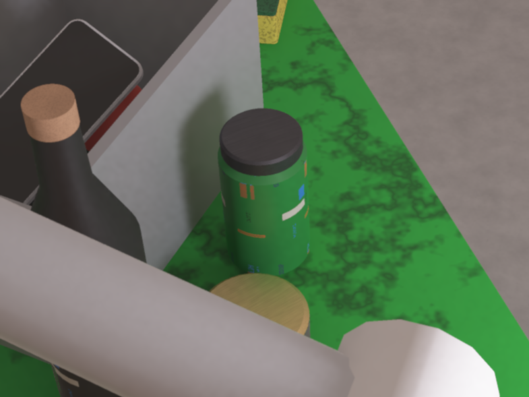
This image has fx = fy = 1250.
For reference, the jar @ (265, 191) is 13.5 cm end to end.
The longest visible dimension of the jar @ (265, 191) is 13.5 cm.
